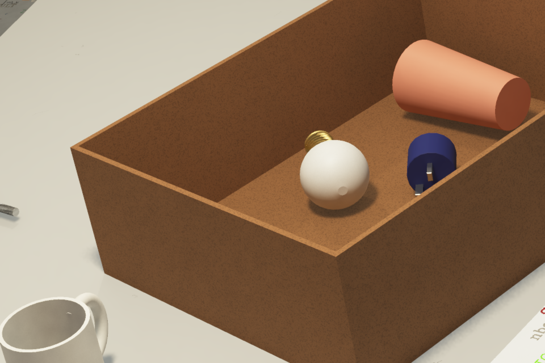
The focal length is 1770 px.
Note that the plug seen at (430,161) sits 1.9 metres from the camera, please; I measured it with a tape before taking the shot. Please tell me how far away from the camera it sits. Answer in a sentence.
The distance from the camera to the plug seen at (430,161) is 1.9 metres.
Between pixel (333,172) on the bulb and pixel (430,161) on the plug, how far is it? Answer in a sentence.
In the real scene, pixel (430,161) on the plug and pixel (333,172) on the bulb are separated by 0.11 metres, point to point.
